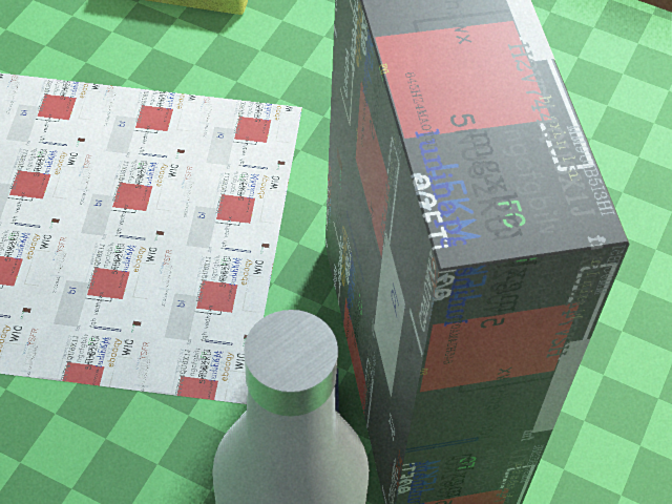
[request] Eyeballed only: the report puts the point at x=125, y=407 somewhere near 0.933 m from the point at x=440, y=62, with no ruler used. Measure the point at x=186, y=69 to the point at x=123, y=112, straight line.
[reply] 0.052 m.
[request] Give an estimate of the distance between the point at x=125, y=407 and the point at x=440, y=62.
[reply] 0.275 m.
